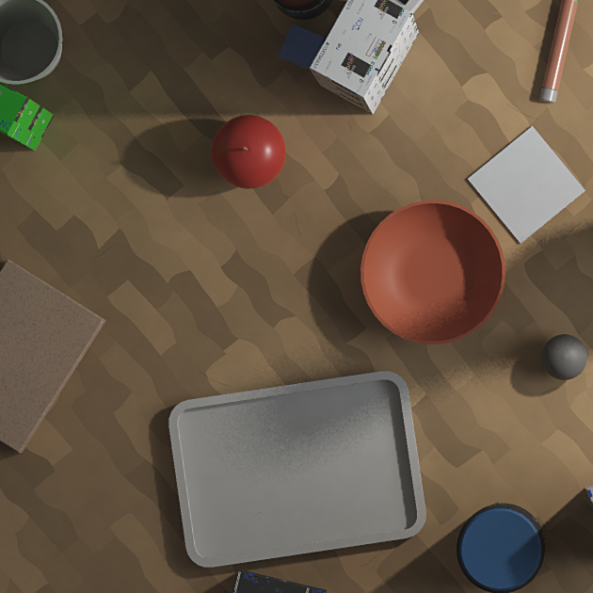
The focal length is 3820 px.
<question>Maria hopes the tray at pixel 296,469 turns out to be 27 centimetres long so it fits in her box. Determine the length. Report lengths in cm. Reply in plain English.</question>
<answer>The true length of the tray at pixel 296,469, not its pixel size, is 22 cm.</answer>
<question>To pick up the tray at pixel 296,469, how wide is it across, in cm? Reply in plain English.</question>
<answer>Measured across, the tray at pixel 296,469 comes to 16 cm.</answer>
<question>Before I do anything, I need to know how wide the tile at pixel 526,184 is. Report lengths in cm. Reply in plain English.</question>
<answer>The tile at pixel 526,184 has a width of 8 cm.</answer>
